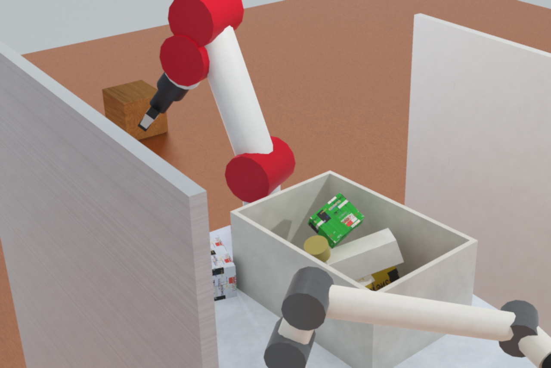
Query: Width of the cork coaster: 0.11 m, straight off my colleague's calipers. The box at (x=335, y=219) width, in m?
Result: around 0.09 m
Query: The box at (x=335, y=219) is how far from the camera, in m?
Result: around 1.61 m
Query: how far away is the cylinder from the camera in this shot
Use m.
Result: around 1.55 m
